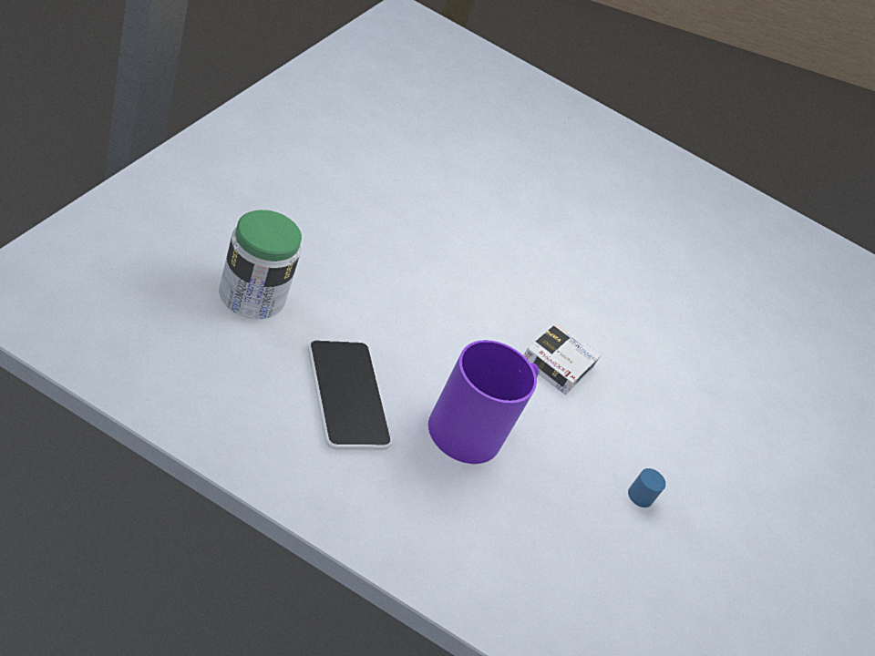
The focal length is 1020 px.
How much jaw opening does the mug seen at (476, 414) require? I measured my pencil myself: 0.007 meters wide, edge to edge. 0.086 meters
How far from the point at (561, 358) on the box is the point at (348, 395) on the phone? 0.293 meters
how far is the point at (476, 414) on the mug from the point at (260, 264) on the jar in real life 0.293 meters
